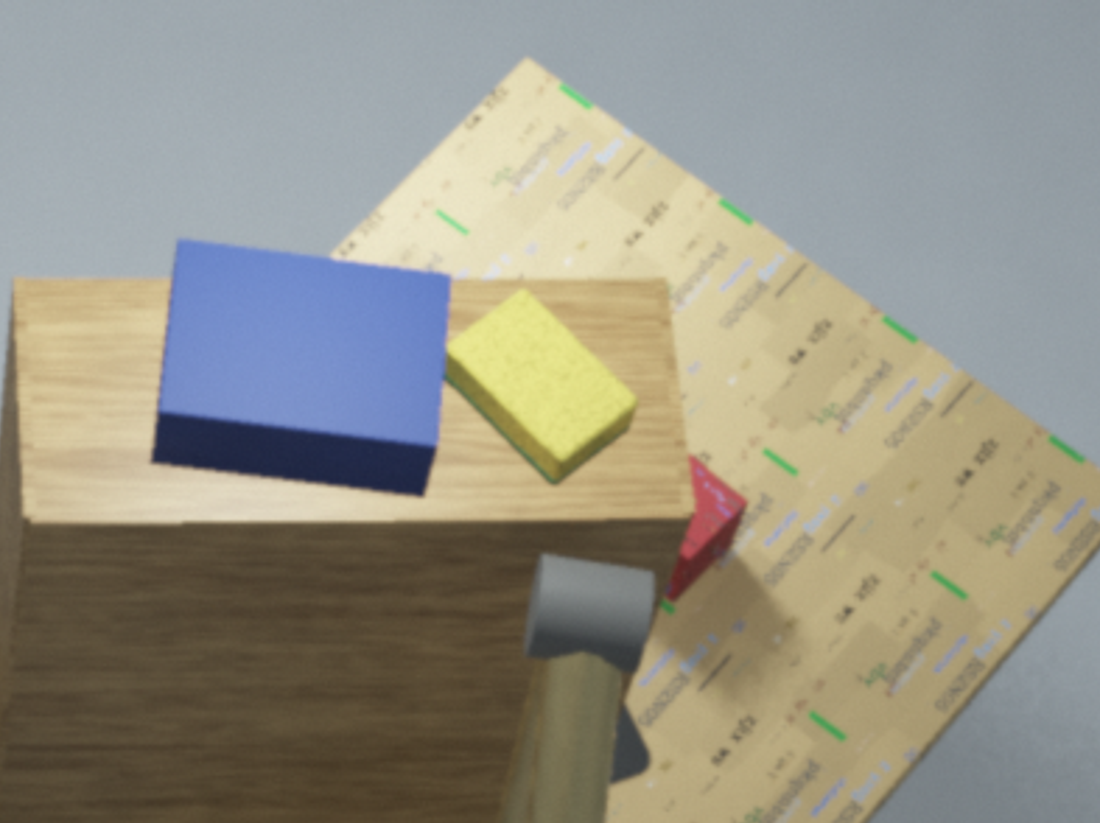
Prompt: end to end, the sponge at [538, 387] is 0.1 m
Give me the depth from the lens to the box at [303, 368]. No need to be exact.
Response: 2.6 m.

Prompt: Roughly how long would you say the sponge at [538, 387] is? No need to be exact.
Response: 0.1 m.

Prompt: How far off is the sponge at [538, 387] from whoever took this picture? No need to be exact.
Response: That's 2.6 m.

